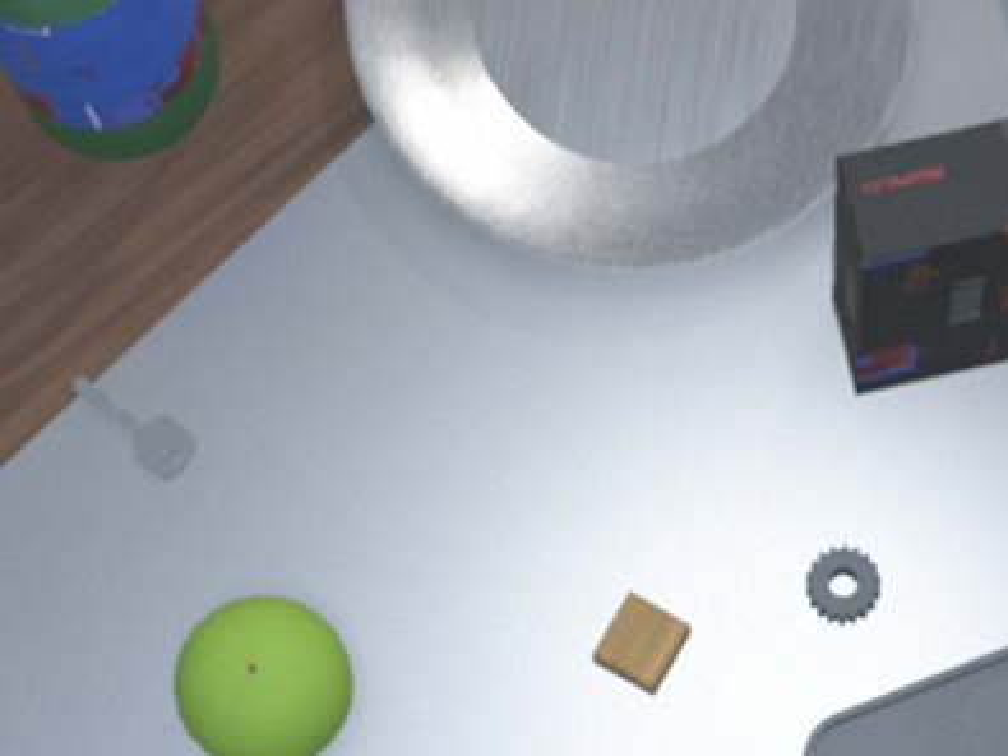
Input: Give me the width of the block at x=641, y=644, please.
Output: 0.03m
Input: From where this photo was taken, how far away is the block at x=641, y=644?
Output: 1.47m
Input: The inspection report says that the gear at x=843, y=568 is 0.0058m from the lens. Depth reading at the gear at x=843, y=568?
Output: 0.0058m can't be right. It looks like about 1.48m.
